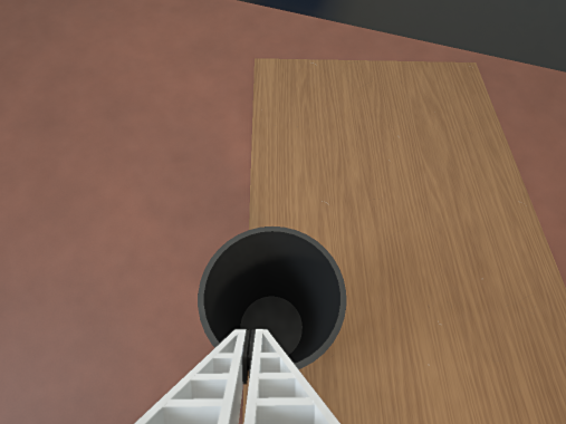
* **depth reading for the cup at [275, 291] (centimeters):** 26
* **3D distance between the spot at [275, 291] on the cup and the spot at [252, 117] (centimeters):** 19
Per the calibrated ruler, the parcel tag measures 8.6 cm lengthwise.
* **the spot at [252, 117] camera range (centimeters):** 36
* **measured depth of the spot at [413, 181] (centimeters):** 33
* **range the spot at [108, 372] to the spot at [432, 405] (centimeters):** 23
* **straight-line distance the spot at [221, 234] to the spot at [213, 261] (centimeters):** 12
